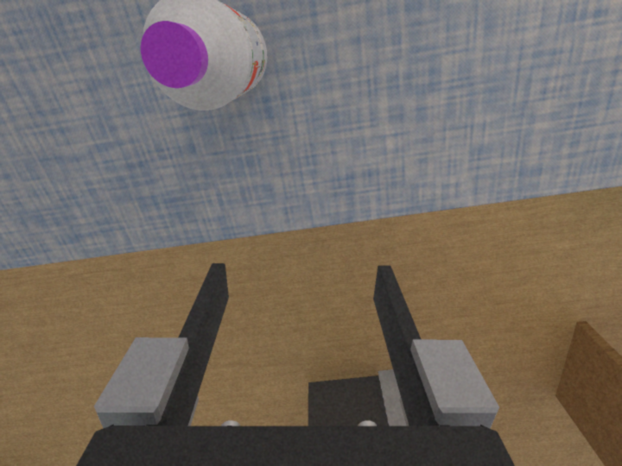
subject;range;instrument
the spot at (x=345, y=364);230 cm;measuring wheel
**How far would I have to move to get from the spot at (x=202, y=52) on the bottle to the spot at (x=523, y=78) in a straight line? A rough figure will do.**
35 cm.

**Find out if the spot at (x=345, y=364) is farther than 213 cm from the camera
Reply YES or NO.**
YES.

